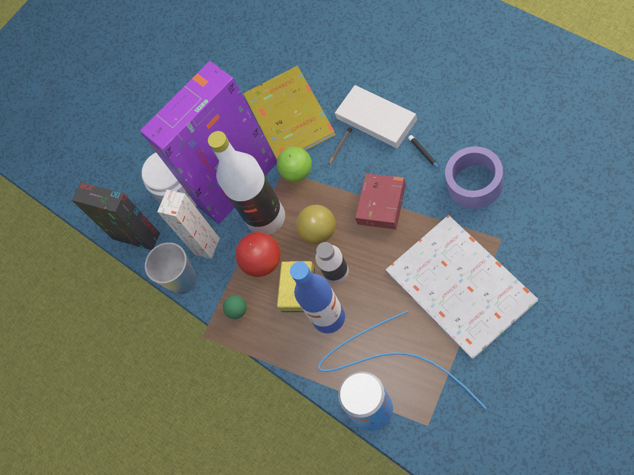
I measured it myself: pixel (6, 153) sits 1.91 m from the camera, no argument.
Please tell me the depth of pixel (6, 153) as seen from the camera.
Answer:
1.91 m
